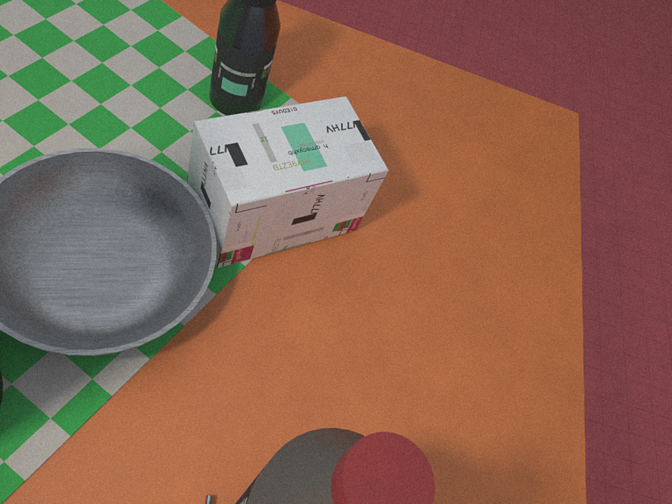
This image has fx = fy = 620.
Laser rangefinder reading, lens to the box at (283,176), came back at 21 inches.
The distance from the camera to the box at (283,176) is 21 inches.
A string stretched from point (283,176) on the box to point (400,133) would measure 10.3 inches.
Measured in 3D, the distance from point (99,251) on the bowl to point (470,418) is 14.7 inches.
